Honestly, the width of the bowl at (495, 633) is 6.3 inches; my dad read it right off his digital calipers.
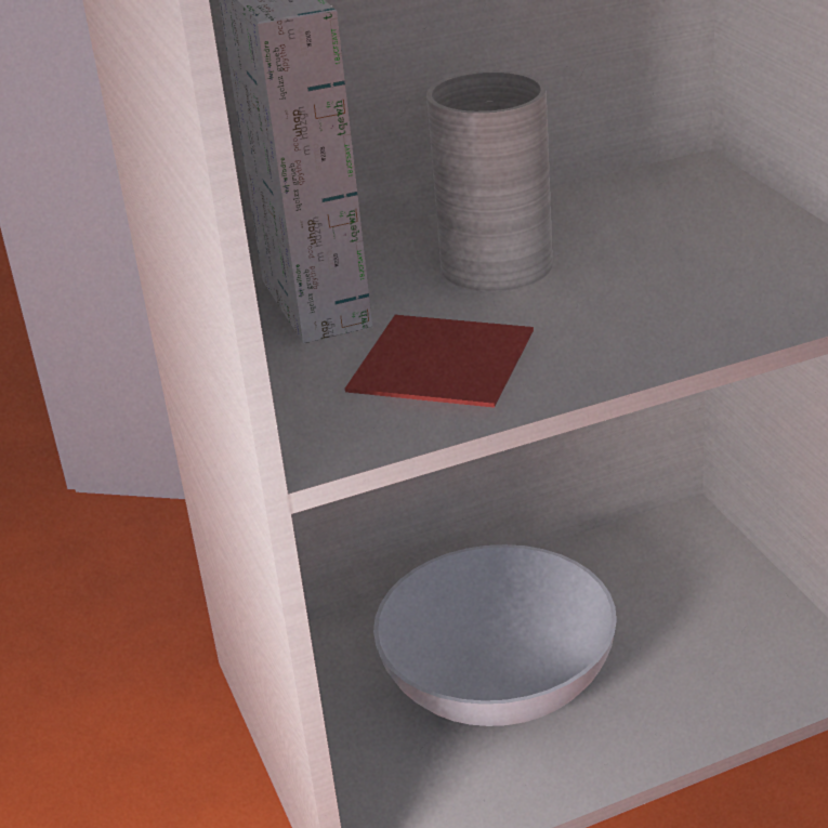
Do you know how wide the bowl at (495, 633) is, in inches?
6.3 inches
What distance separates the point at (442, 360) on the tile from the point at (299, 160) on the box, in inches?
5.1 inches
